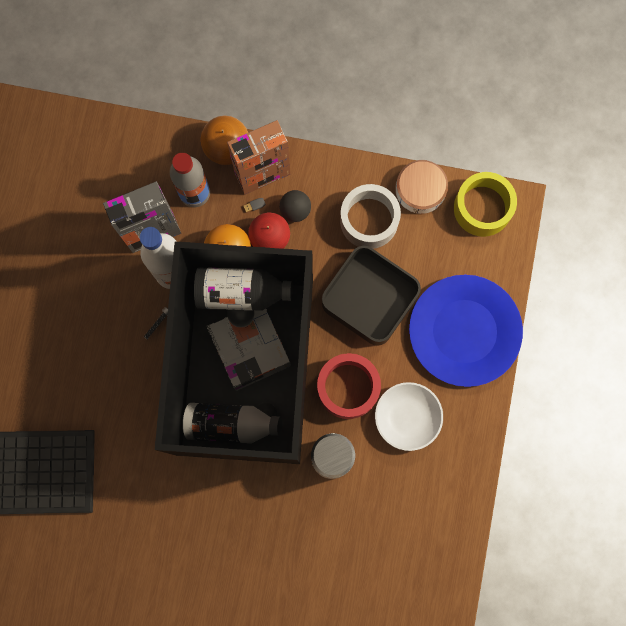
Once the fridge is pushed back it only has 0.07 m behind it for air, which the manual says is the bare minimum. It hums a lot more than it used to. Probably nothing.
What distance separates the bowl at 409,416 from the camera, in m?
approx. 1.63 m
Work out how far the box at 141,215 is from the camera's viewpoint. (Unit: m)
approx. 1.52 m
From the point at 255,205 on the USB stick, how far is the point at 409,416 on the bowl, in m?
approx. 0.43 m
